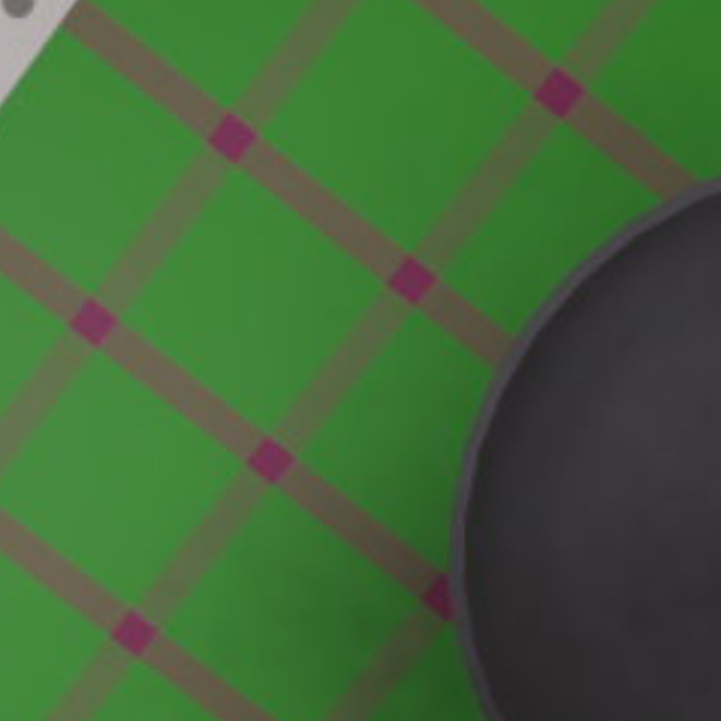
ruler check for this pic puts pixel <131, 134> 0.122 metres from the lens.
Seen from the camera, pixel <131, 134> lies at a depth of 0.122 metres.
